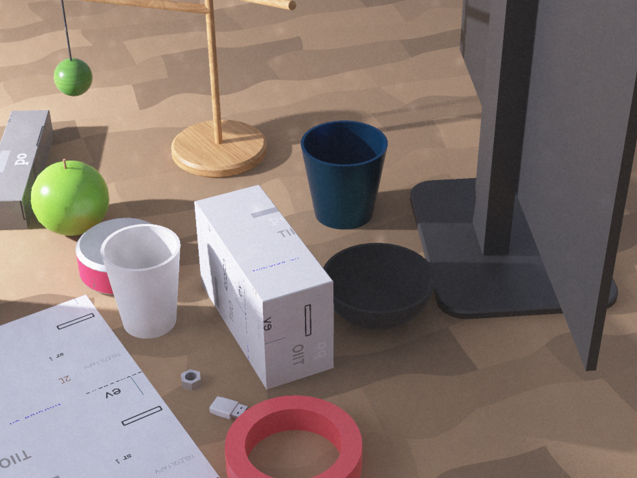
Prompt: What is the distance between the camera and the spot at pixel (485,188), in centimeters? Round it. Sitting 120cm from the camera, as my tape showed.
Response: 120cm

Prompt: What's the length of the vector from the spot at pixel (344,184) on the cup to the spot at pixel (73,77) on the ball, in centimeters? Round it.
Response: roughly 34cm

